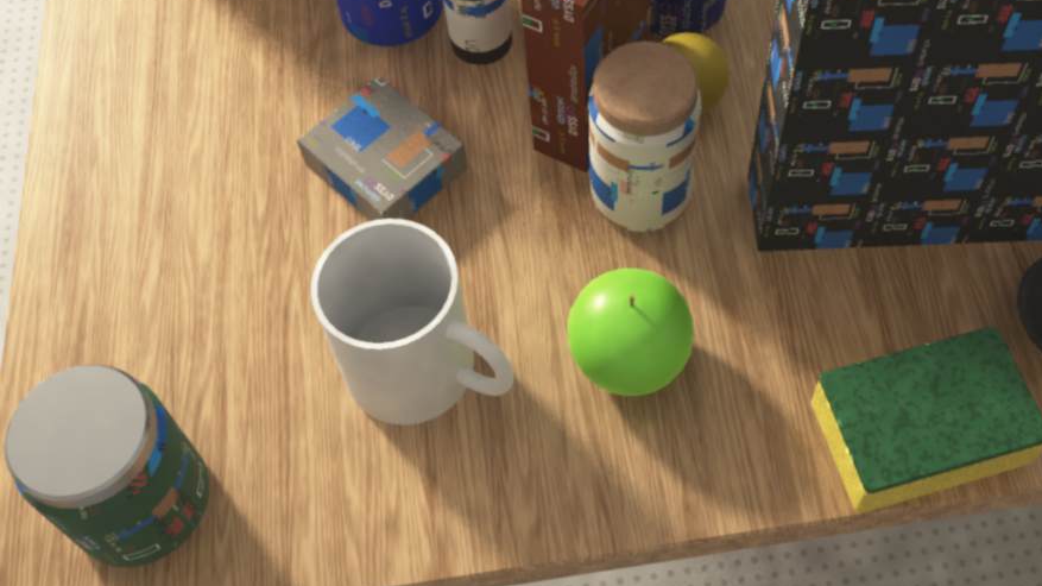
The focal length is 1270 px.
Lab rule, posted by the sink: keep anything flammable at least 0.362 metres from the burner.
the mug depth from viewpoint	0.783 metres
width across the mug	0.075 metres
